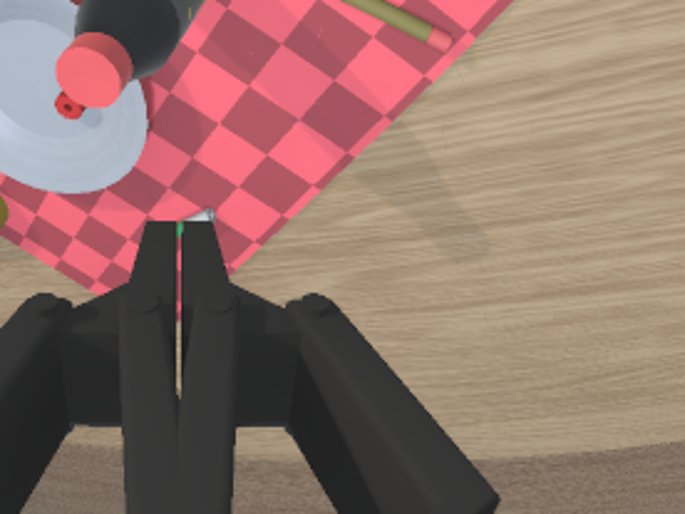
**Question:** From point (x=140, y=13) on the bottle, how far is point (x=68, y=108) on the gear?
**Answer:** Around 17.8 centimetres.

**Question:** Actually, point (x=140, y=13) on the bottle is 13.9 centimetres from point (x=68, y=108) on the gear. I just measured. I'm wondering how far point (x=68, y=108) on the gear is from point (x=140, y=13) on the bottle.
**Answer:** It's 13.9 centimetres.

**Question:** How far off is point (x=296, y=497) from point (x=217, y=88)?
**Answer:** 200.7 centimetres

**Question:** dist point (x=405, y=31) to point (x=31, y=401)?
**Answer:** It comes to 23.6 centimetres.

